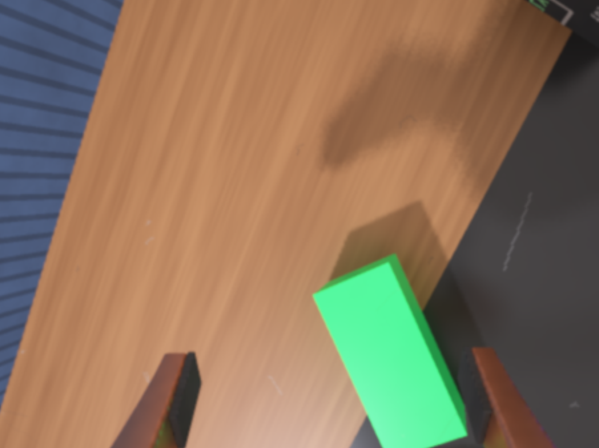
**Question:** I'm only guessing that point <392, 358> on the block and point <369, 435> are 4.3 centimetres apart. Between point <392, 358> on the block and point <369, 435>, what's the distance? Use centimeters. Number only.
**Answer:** 5.3

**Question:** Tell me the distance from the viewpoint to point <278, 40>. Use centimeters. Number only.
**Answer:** 21.6

